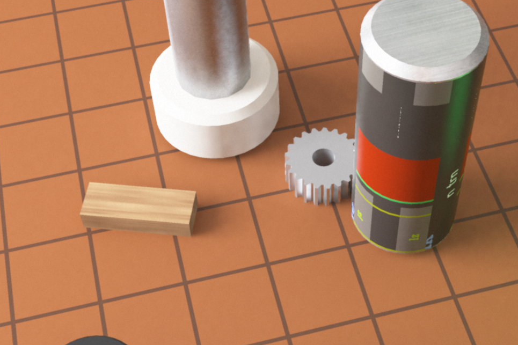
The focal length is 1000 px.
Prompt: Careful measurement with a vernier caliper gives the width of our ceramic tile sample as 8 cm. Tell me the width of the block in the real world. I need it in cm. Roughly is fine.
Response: Around 2 cm

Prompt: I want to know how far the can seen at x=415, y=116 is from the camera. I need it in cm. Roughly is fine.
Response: Around 41 cm

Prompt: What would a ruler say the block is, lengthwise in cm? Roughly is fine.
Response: Around 6 cm

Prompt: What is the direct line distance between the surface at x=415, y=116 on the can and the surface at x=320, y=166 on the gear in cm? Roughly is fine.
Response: Around 11 cm

